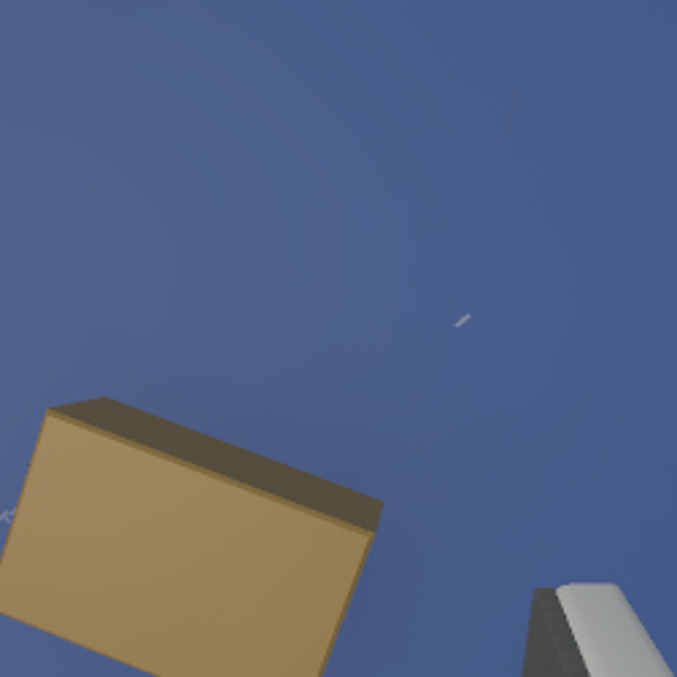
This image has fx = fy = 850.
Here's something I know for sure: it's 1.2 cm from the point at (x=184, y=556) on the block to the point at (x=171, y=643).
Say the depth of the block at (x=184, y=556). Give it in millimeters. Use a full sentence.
In camera coordinates, the block at (x=184, y=556) has a depth of 109 mm.

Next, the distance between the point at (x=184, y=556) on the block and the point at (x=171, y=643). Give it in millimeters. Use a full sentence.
The Euclidean distance from the point at (x=184, y=556) on the block to the point at (x=171, y=643) measures 12 mm.

